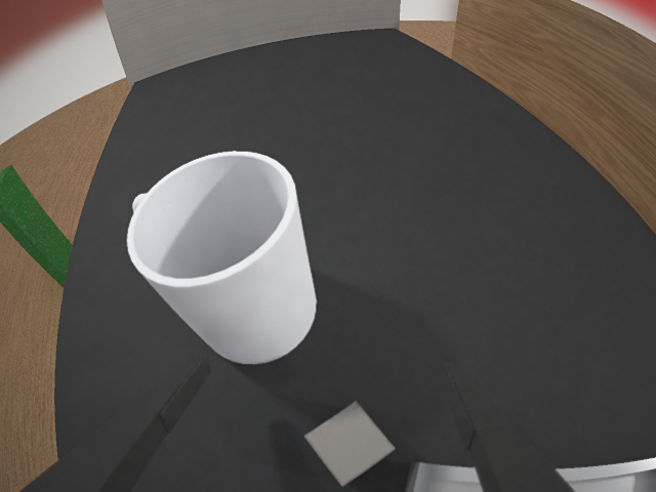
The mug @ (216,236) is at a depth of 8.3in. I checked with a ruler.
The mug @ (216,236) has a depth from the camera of 8.3in.
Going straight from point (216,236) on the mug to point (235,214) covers 0.9in.
